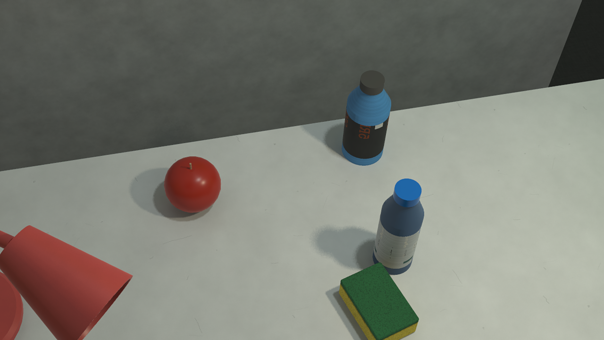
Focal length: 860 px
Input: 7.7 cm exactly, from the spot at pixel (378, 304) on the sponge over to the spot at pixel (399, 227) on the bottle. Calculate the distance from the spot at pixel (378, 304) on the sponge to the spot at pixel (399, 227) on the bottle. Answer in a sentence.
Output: It's 7.7 cm.
